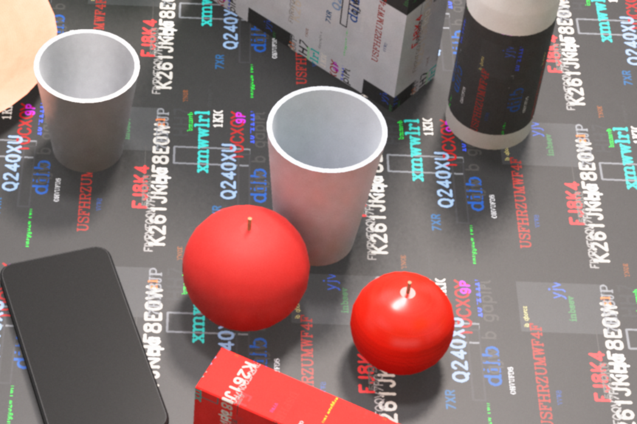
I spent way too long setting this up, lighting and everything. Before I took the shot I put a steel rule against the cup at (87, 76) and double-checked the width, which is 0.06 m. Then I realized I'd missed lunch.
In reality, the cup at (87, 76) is 0.06 m wide.
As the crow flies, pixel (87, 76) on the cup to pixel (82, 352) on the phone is 0.21 m.
